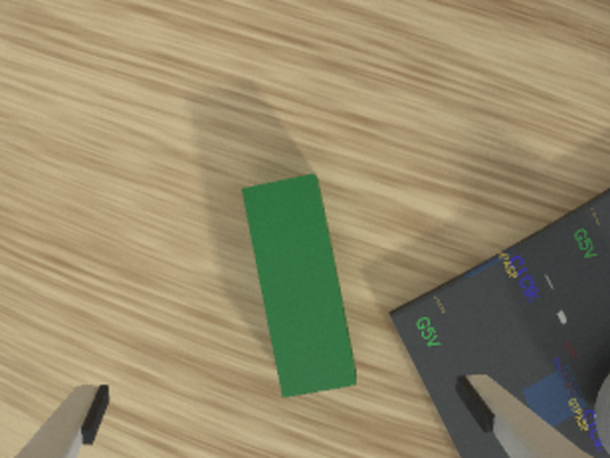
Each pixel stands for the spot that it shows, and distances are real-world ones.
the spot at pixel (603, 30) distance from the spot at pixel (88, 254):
22.2 cm
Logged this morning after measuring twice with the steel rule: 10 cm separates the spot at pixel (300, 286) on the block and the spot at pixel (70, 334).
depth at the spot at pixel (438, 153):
26 cm
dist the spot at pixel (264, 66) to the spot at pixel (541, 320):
14.3 cm
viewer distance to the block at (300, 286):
24.2 cm
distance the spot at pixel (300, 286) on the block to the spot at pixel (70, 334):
10 cm
